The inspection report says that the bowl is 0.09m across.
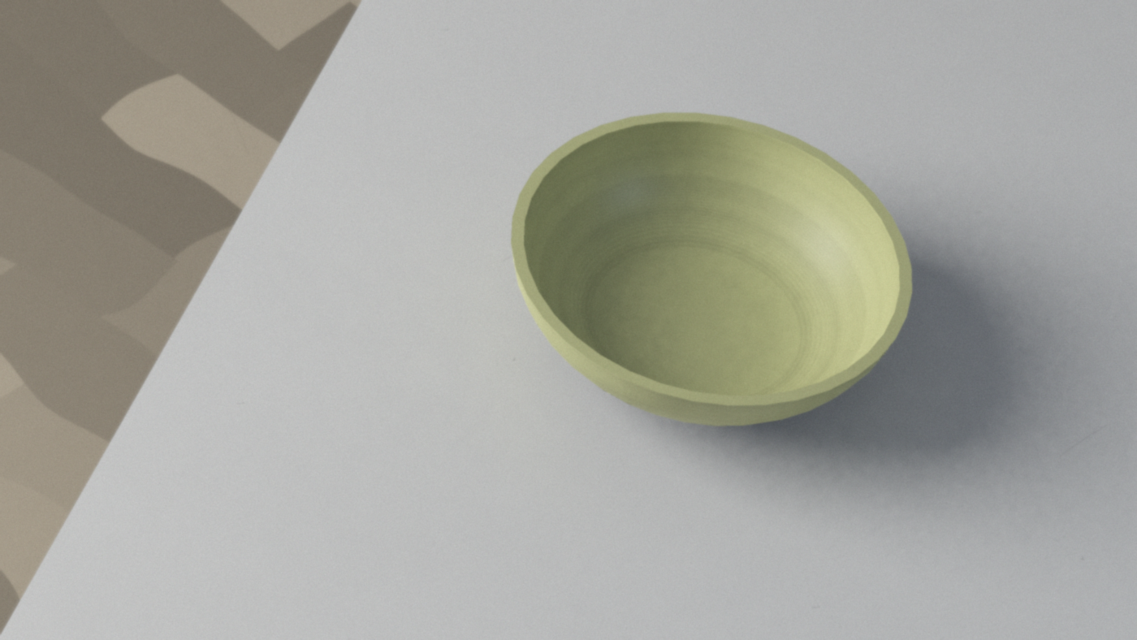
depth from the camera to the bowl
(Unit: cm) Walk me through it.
Physical size = 9.0 cm (from the question)
Edges: (515, 269), (910, 269)
Apparent size = 910 - 515 = 395 px
Focal length ~ 5020 px
Depth = focal length * physical size / apparent size = 5020 * 9.0 / 395 = 114.4 cm
